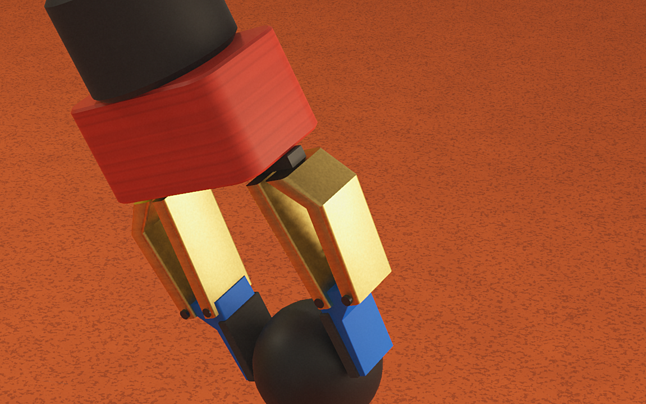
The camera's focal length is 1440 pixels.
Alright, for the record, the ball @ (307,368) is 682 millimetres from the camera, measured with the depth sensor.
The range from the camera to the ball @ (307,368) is 682 millimetres.
